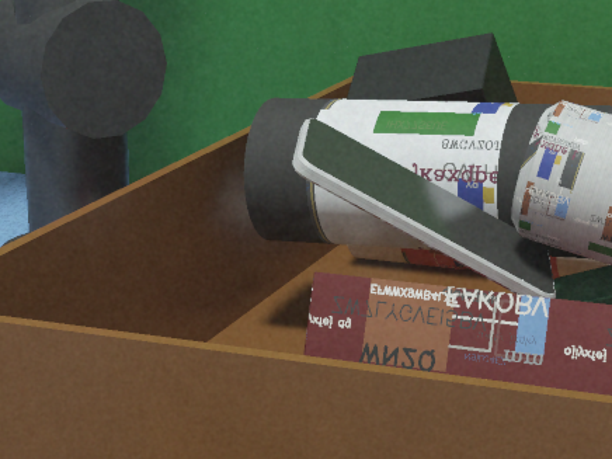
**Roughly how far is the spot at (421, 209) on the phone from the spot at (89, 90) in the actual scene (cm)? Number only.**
27.8

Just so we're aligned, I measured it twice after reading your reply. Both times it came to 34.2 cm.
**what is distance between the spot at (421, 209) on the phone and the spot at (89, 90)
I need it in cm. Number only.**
34.2

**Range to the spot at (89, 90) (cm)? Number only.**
125.3

